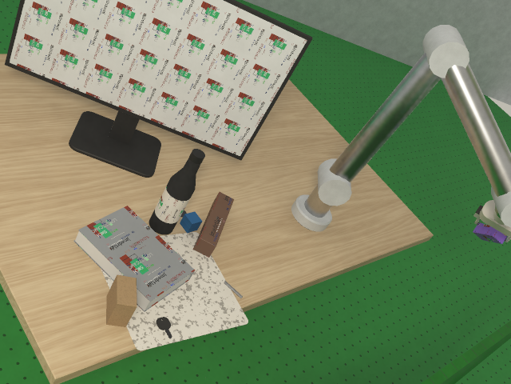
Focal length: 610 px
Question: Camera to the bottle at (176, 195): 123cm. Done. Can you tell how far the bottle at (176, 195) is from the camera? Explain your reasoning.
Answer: Distance ≈ 123.0 cm (given)
So the depth is 123.0 cm.
